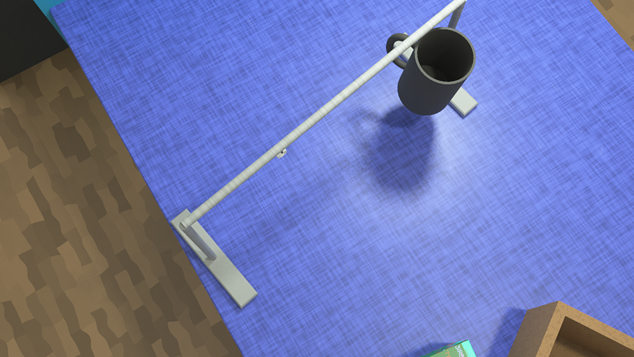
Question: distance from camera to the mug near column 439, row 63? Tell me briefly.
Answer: About 86.2 centimeters.

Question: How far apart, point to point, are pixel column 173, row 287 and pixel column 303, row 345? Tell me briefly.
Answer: Around 96.8 centimeters.

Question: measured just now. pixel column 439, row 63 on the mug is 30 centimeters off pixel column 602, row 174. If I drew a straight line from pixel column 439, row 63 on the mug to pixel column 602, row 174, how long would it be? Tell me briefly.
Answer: I get 30 centimeters.

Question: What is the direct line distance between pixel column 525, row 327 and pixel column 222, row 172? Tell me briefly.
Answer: It comes to 47.1 centimeters.

